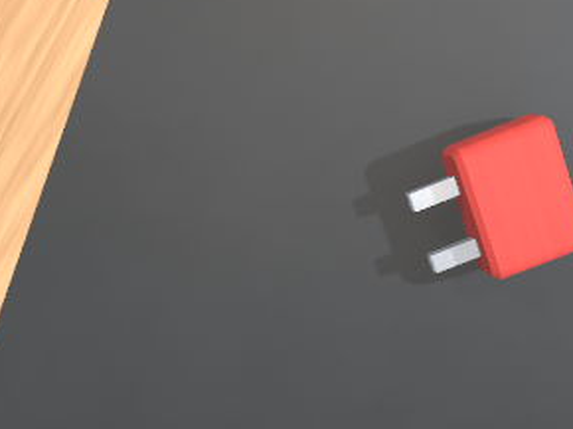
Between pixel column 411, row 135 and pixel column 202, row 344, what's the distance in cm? 10.2 centimetres
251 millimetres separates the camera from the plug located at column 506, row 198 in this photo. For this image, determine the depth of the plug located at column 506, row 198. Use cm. 25.1 centimetres
